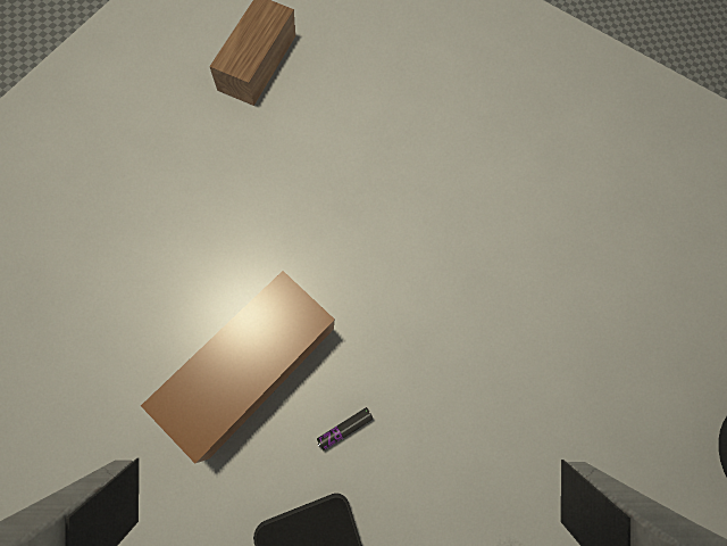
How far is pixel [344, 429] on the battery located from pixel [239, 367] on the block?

3.6 inches

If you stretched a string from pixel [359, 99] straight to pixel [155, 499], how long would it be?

14.8 inches

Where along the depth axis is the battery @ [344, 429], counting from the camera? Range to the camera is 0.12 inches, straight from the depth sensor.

I think there's been a mix-up: it looks like 13.5 inches, not 0.12 inches.

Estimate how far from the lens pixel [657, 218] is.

16.9 inches

